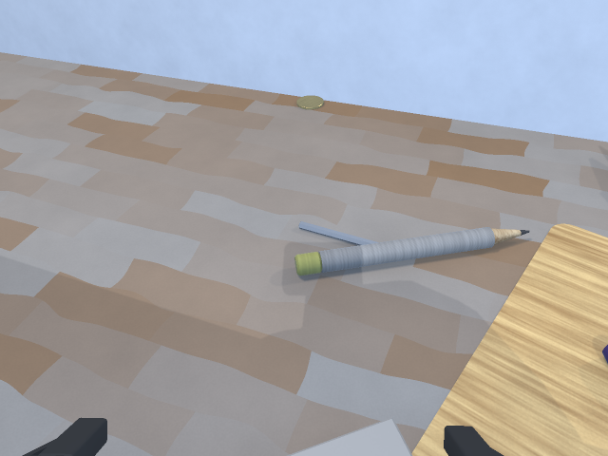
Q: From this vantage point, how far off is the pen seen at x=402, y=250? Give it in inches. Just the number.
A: 10
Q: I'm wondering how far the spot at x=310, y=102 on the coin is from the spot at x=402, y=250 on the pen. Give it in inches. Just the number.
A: 7
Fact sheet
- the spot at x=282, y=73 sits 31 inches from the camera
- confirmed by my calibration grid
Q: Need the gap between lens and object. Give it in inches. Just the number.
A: 31
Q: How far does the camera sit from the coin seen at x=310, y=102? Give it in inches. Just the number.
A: 15
